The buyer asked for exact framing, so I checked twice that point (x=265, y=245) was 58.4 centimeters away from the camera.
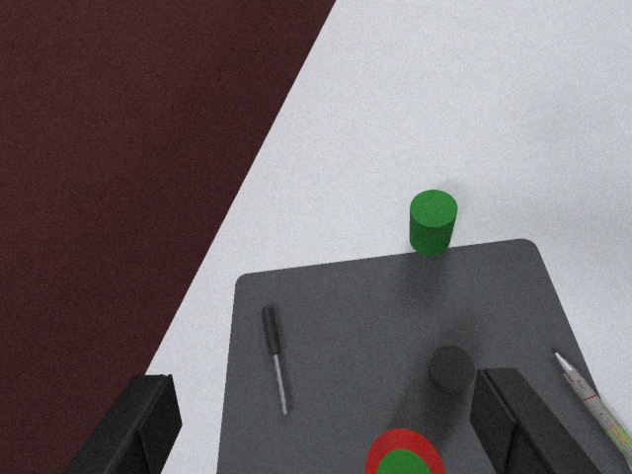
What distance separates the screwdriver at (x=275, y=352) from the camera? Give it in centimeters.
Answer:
46.9
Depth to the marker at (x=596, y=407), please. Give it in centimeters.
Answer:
36.1
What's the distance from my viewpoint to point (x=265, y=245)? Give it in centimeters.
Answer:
58.4
